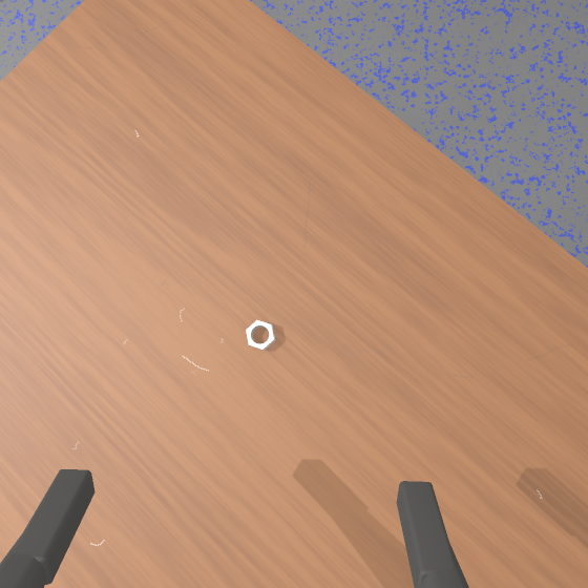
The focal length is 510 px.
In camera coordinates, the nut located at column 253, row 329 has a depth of 18.9 centimeters.
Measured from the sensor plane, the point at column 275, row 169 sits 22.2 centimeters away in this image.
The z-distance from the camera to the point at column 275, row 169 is 22.2 centimeters.
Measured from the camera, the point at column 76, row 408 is 21 centimeters away.
